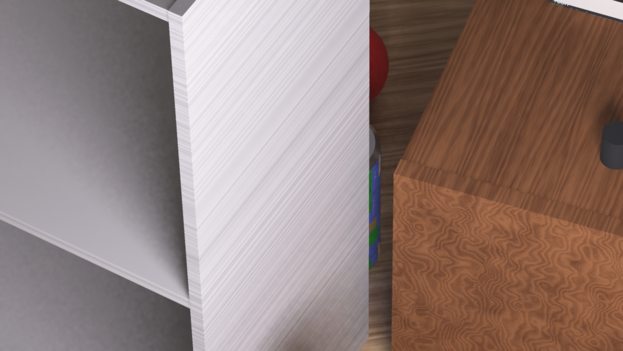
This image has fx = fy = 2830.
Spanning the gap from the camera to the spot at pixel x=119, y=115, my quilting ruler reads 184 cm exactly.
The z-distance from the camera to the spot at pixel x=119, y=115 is 184 cm.
